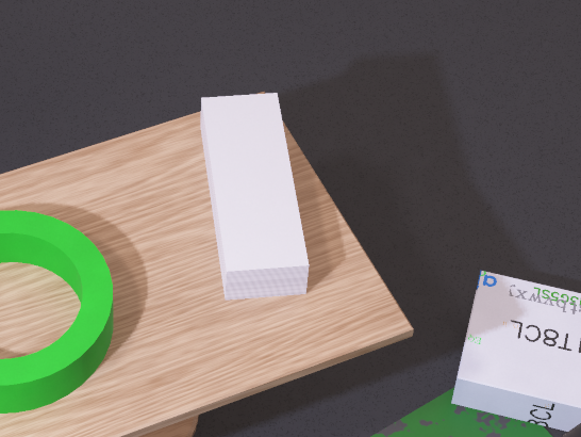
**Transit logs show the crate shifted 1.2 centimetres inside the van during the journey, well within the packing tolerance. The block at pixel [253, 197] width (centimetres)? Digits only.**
4.4

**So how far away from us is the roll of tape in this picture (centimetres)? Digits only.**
84.4

